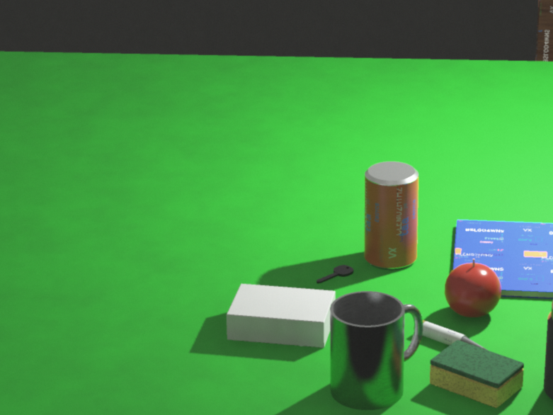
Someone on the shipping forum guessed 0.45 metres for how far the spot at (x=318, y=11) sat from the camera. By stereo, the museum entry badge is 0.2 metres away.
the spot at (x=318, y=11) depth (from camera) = 5.27 metres
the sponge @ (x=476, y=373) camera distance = 1.79 metres
